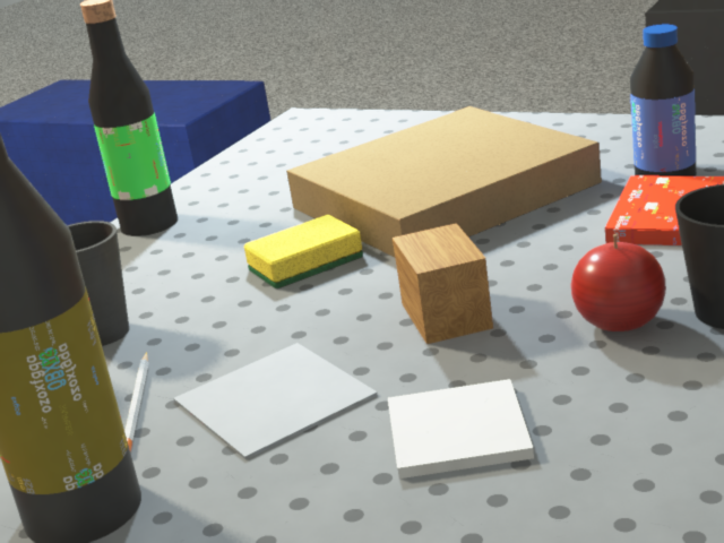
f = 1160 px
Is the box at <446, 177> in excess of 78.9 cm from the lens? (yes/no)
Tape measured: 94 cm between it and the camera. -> yes
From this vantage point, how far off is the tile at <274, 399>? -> 72.6 cm
